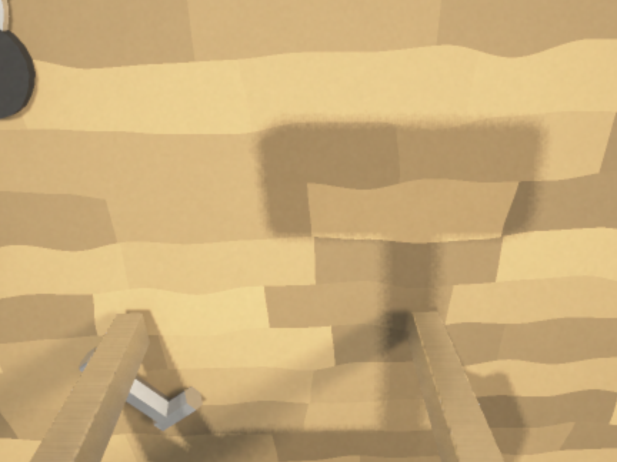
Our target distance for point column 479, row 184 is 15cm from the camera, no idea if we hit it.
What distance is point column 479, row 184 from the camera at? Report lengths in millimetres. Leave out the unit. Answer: 130
